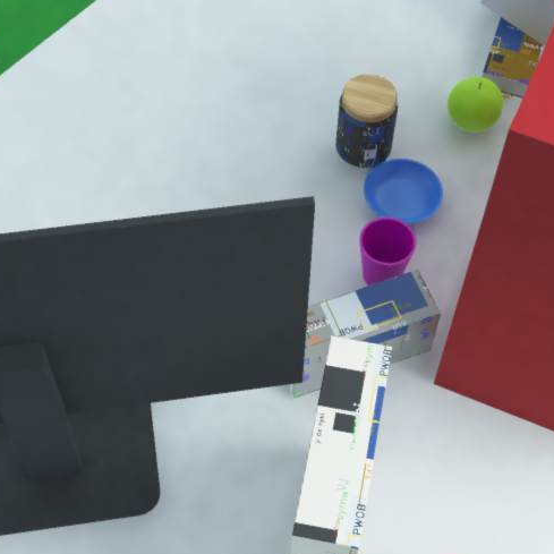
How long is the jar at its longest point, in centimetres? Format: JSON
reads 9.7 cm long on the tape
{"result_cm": 9.7}

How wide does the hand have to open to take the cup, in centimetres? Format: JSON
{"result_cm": 5.5}

